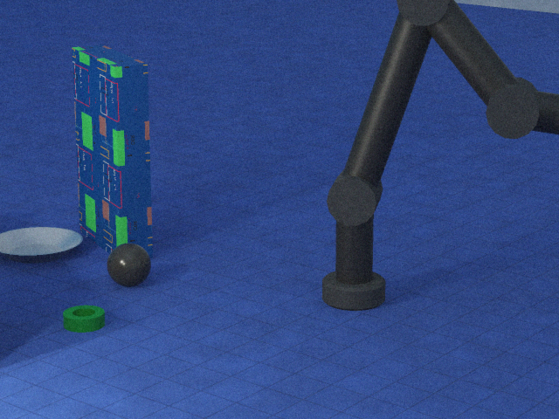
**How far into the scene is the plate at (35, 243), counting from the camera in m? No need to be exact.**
around 2.3 meters

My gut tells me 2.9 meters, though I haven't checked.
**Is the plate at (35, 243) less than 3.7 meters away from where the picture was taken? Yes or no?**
yes

